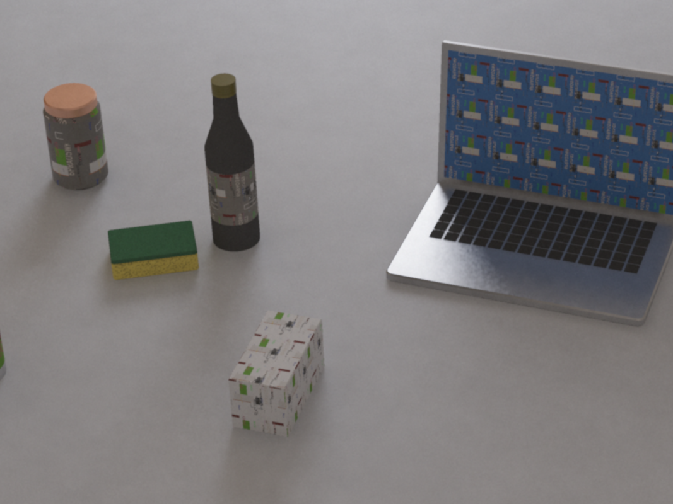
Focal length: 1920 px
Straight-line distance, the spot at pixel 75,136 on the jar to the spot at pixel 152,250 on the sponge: 0.2 m.
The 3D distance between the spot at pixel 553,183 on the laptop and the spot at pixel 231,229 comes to 0.4 m.
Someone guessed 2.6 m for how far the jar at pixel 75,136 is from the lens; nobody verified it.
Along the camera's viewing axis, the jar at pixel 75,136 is 2.5 m out.
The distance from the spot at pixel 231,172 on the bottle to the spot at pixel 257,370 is 0.3 m.
